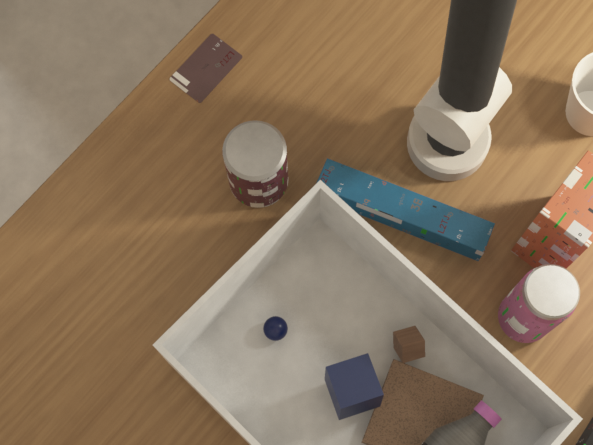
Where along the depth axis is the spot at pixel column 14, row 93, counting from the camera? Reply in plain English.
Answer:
It's about 202.2 cm away.
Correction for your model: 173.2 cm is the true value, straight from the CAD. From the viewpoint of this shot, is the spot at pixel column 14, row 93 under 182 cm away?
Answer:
Yep
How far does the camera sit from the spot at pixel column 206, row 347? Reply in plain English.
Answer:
The camera is 101.2 cm from the spot at pixel column 206, row 347.
